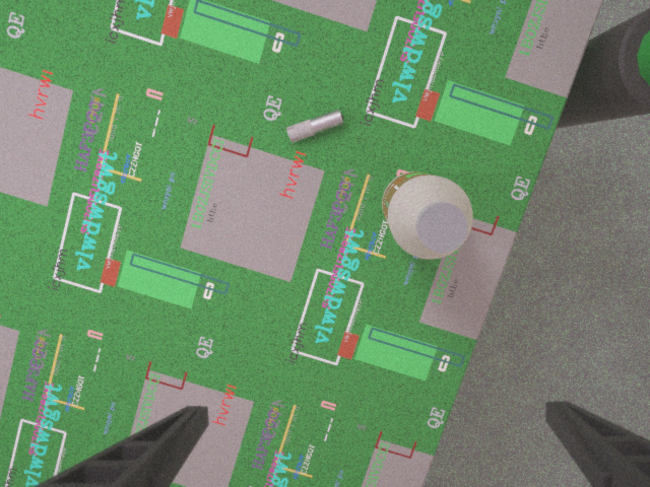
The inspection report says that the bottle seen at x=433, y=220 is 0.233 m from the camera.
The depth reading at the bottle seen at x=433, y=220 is 0.233 m.
